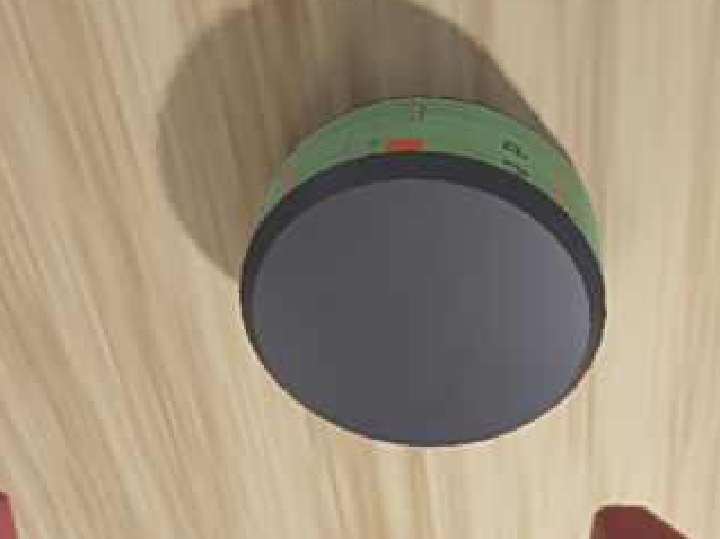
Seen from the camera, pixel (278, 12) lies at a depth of 228 mm.
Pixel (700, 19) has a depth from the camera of 218 mm.
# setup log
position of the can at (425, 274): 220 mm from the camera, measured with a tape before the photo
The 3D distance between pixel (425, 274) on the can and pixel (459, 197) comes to 21 mm.
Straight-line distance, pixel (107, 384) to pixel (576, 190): 152 mm.
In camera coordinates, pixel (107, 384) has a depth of 299 mm.
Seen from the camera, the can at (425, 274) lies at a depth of 220 mm.
